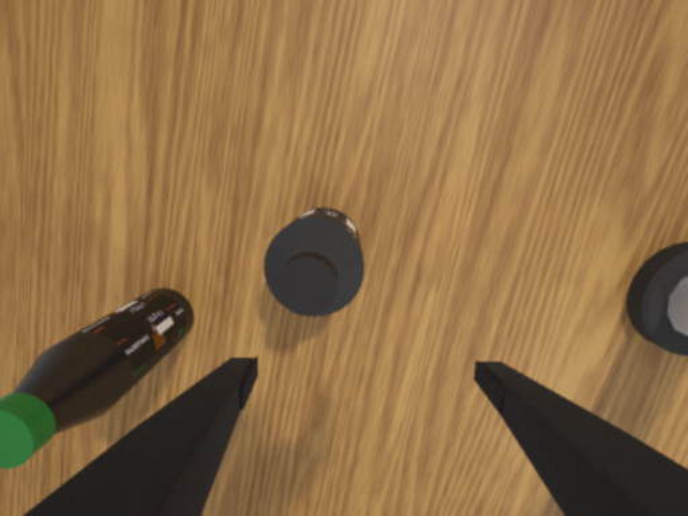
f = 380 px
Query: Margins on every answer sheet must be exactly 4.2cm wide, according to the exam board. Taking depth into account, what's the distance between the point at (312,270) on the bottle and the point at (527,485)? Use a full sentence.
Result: Taking depth into account, the point at (312,270) on the bottle and the point at (527,485) are 32cm apart.
